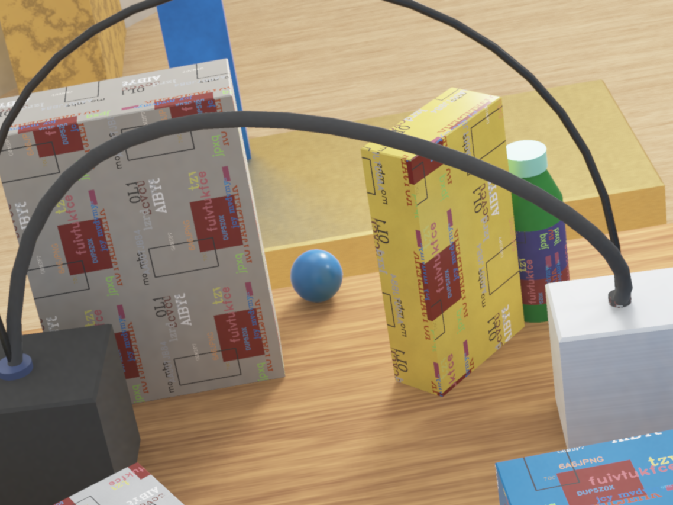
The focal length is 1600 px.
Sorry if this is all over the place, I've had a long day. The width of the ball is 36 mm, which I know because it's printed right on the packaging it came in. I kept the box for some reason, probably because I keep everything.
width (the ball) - 36 mm.
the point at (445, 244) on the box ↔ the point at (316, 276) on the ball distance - 157 mm.
